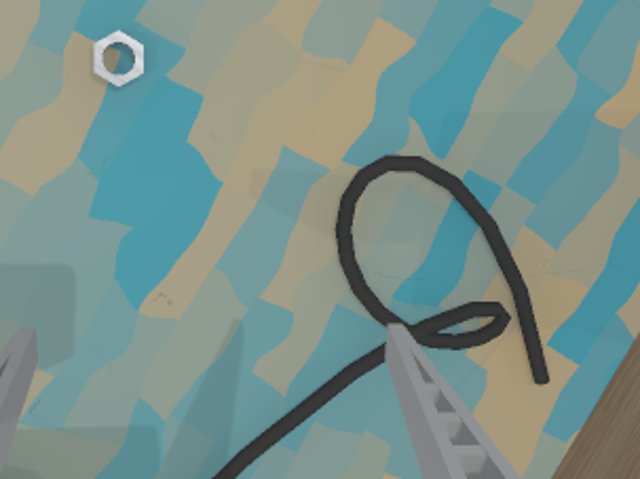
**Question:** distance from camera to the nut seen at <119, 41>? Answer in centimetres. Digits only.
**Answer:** 26.3

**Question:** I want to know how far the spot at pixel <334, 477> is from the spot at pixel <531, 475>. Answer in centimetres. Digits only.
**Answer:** 8.2

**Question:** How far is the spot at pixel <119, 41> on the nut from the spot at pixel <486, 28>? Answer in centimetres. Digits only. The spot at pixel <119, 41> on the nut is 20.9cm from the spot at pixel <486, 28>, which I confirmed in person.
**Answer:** 20.9

